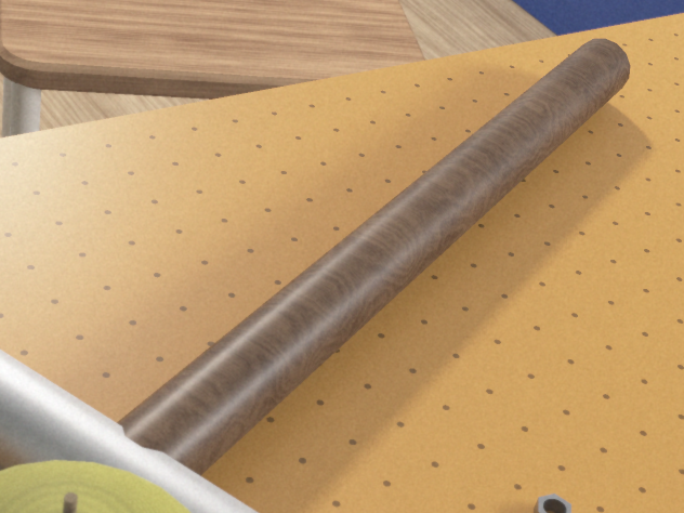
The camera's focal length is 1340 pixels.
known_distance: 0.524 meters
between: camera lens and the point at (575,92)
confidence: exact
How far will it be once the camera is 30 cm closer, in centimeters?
22.4 cm.
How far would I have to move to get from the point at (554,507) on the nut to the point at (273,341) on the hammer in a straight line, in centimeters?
9.2 cm.
